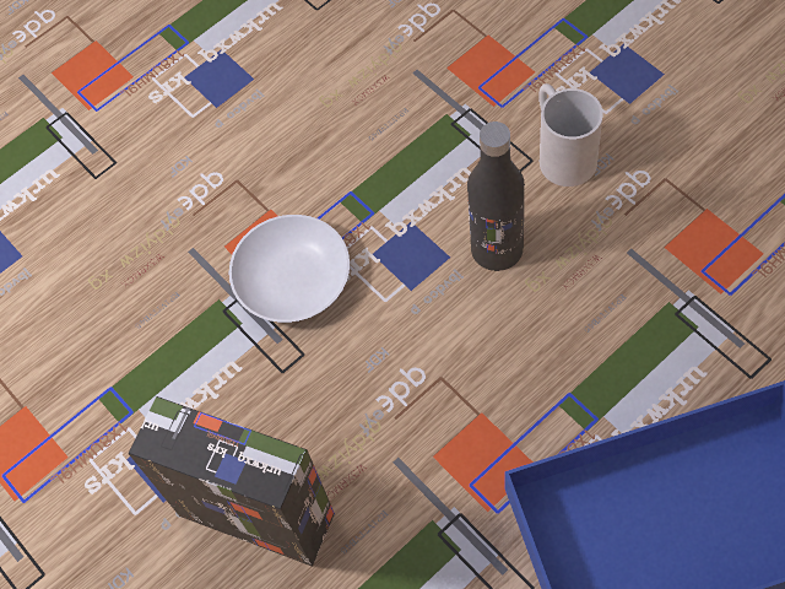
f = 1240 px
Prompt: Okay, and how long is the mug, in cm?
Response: ~11.4 centimeters

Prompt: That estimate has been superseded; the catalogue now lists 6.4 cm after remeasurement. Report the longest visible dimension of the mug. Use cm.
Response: 6.4 centimeters

